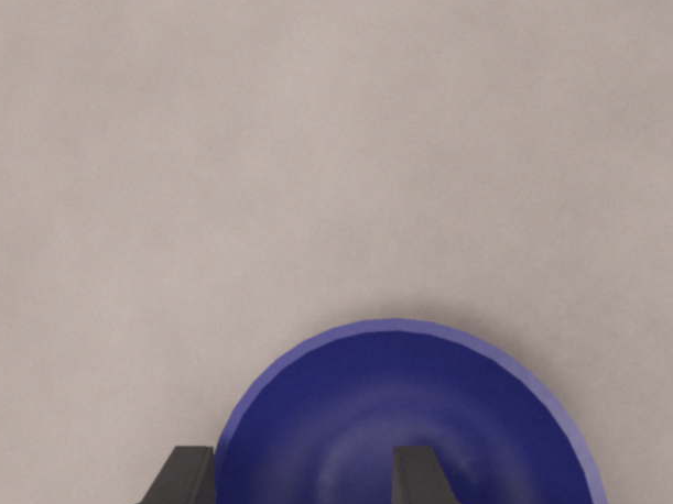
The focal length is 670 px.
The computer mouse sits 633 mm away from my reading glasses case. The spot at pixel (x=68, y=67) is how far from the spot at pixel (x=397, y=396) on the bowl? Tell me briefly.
Approximately 161 mm.
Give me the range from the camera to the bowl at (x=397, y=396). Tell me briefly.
Roughly 181 mm from the viewpoint.
